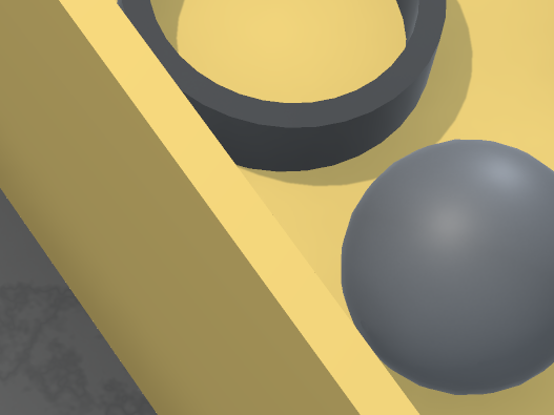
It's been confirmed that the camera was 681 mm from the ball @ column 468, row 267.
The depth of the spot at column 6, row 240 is 744 mm.
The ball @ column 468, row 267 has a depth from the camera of 681 mm.
